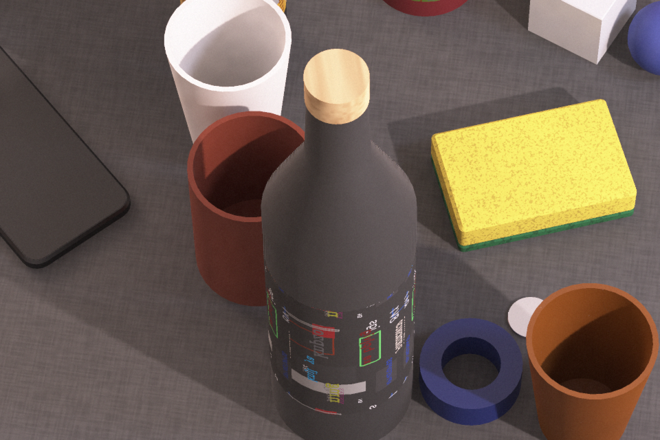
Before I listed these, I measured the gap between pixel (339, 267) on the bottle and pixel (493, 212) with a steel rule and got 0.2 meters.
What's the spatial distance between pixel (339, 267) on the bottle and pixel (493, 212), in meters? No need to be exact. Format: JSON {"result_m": 0.2}
